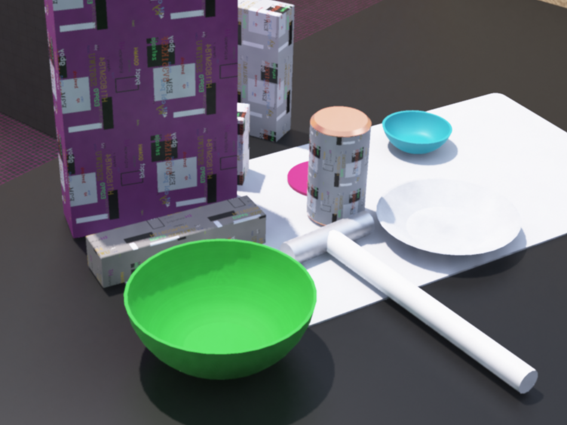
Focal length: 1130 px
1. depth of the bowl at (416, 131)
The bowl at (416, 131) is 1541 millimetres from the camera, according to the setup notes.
1541 millimetres
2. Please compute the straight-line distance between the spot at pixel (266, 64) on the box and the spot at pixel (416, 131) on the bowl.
231 millimetres
